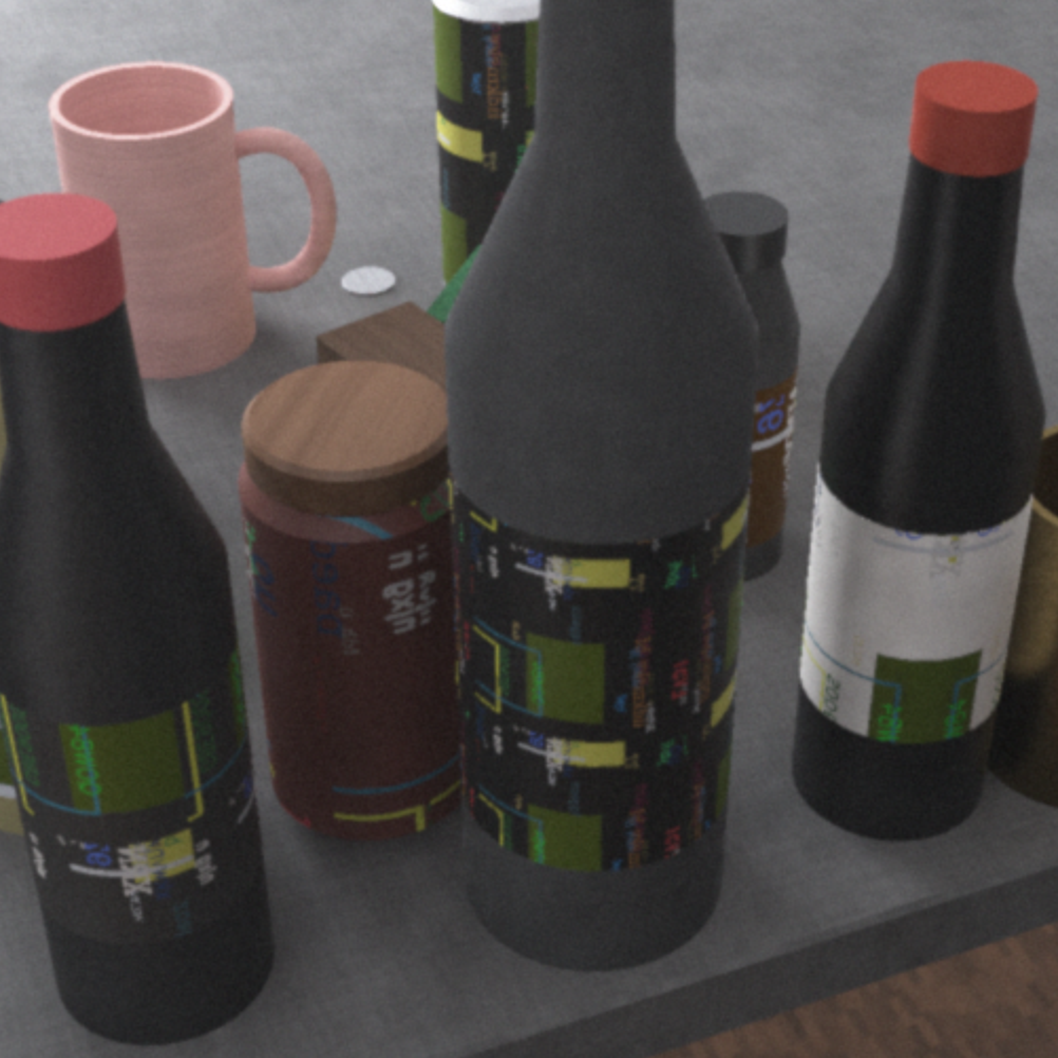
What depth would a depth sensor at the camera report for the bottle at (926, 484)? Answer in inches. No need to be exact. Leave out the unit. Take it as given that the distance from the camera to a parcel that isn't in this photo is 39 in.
21
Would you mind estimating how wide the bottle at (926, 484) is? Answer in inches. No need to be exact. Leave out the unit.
2
